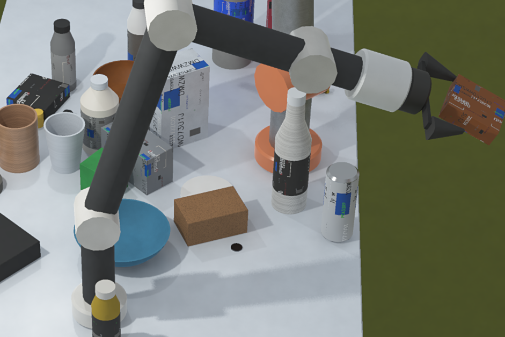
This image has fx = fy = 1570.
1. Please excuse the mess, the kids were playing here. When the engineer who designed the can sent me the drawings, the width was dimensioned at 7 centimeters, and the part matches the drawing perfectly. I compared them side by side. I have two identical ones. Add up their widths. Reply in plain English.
Going by the figure you gave, it's 14 centimeters.
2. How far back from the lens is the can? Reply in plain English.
Depth: 335 centimeters.
